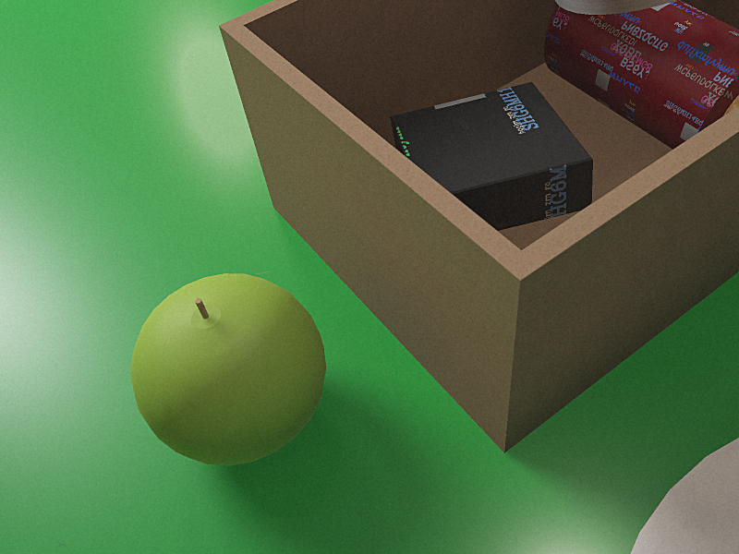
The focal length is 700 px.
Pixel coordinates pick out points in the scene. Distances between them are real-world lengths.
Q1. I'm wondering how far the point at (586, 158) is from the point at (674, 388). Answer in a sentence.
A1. It comes to 0.111m.

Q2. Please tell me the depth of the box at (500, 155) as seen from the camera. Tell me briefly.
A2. Around 0.318m.

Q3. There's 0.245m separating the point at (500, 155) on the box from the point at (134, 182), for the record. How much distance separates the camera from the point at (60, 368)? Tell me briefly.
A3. Depth: 0.359m.

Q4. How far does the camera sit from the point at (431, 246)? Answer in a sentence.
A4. That's 0.254m.

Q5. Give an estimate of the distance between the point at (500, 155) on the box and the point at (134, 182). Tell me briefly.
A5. Using the given value, 0.245m.

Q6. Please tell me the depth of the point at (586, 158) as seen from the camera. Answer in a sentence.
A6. It's 0.304m away.

